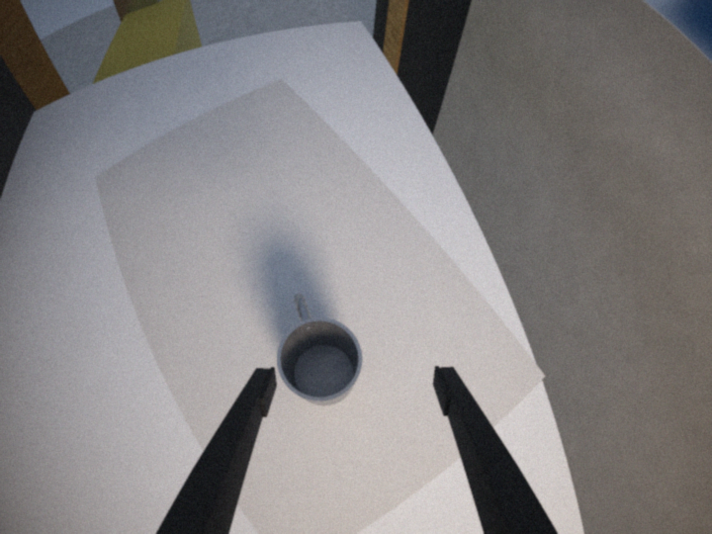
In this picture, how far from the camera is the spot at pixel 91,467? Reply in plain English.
284 mm from the camera.
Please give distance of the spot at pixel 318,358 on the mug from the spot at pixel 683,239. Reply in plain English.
517 mm or so.
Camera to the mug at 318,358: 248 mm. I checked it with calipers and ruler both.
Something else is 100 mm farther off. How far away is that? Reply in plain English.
It works out to 348 mm.
